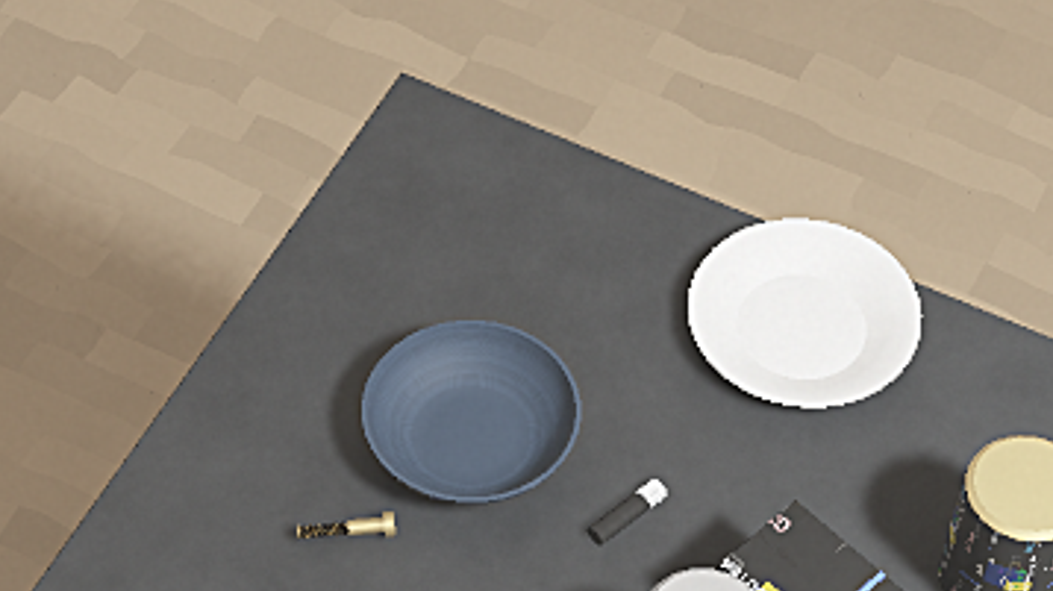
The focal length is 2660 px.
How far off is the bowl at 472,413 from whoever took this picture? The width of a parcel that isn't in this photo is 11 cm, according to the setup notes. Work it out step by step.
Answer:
Real span ~ 13.9 cm
Opposite edges: (363, 413), (580, 413)
Span in the image = 580 - 363 = 217 px
Depth = focal length * real span / span in the image = 2660 * 13.9 / 217 = 170.4 cm
